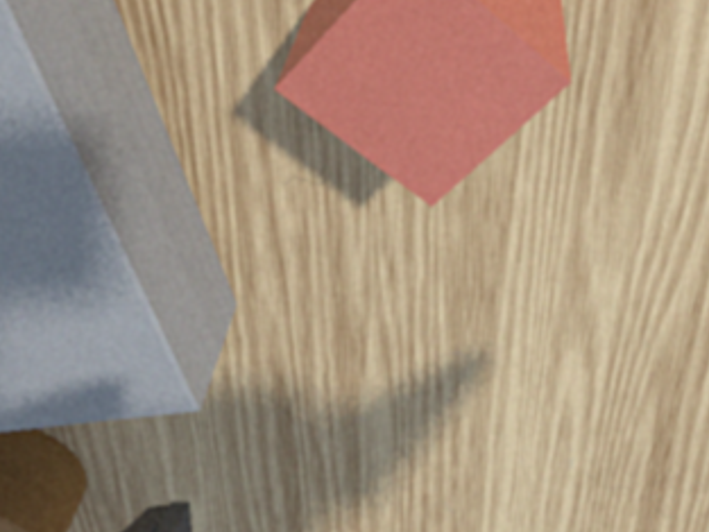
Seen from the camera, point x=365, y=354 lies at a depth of 26 cm.
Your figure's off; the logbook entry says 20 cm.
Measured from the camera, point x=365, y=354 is 20 cm away.
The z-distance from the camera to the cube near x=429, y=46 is 12 cm.
